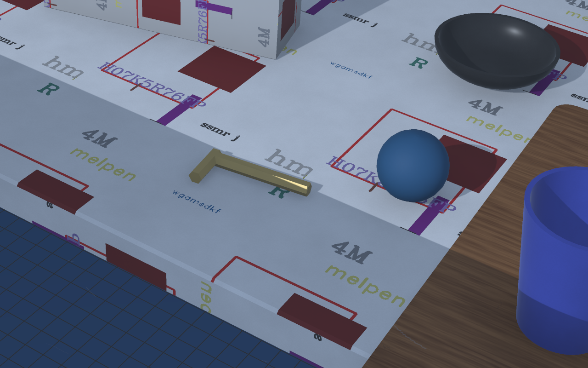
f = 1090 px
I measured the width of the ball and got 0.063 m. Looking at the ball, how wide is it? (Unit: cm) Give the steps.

Actual size = 6.3 cm (from the question)
So the width is 6.3 cm.
